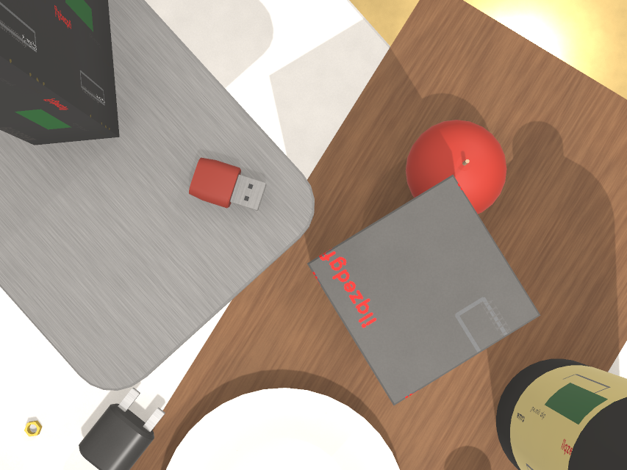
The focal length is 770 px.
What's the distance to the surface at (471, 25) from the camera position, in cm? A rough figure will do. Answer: 55
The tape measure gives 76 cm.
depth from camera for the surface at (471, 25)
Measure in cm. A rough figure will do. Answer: 76
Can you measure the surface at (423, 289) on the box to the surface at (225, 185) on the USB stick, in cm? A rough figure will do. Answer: 13
